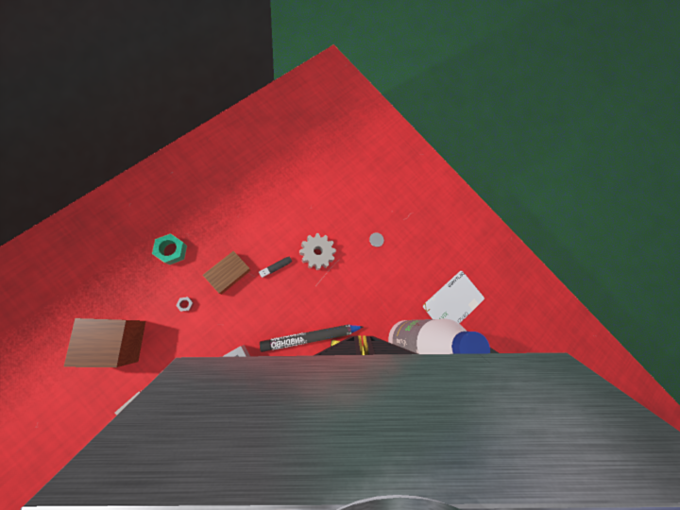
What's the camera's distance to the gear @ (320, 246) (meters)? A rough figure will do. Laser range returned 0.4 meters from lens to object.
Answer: 0.4 meters
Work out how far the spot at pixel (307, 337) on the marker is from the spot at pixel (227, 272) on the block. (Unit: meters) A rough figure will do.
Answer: 0.13 meters
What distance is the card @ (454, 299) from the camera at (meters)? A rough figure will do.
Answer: 0.43 meters
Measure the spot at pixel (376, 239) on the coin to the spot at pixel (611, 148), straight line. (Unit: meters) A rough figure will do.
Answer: 1.63 meters
